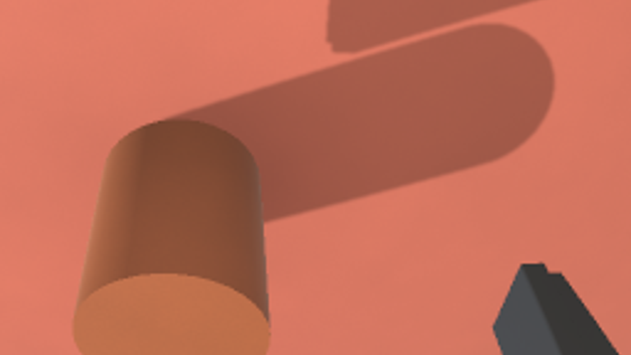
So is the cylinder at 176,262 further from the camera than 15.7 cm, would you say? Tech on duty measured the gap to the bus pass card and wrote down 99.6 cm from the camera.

No

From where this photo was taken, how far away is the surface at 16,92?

Roughly 14.5 cm

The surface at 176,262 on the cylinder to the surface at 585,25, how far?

Roughly 11 cm

